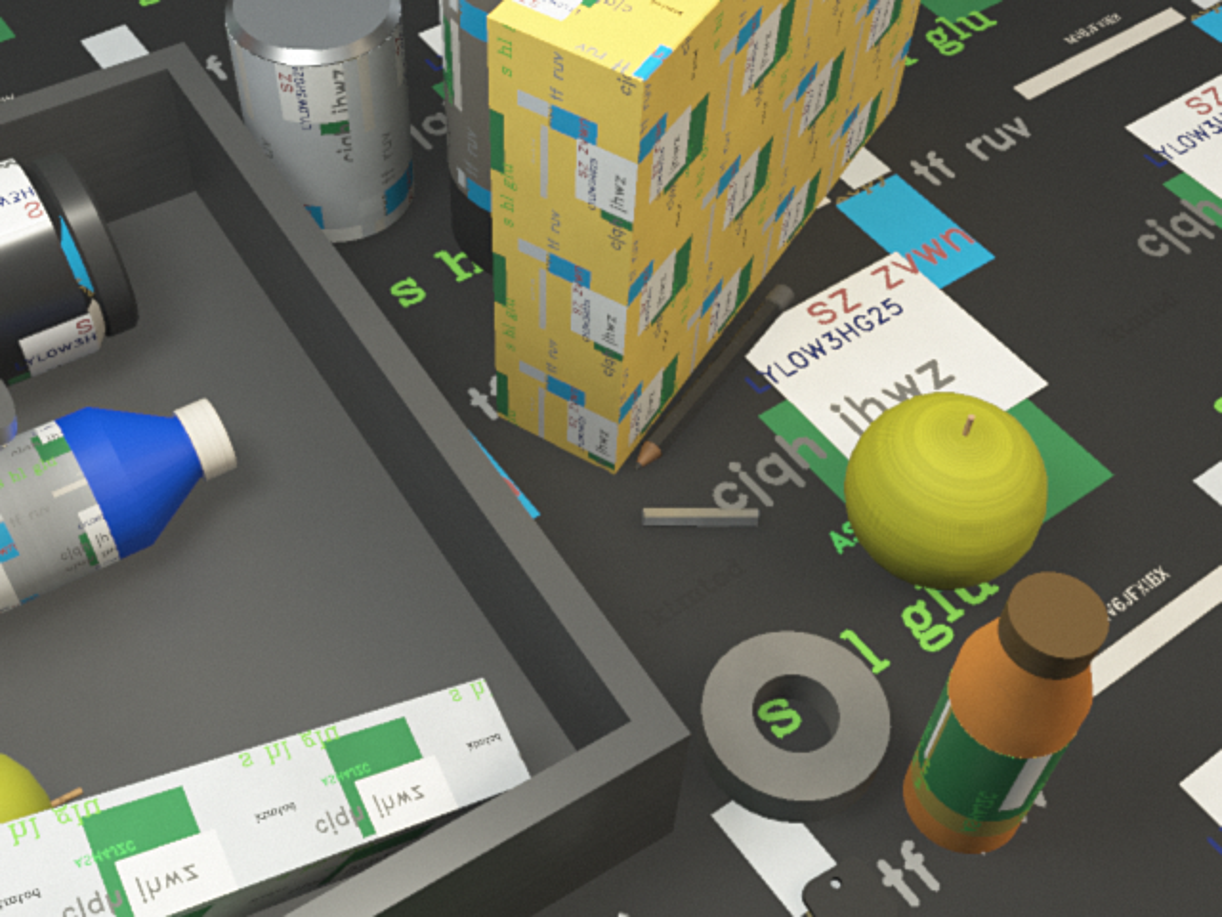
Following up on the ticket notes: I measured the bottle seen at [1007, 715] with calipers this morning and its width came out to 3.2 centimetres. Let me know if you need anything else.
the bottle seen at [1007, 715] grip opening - 3.2 centimetres.
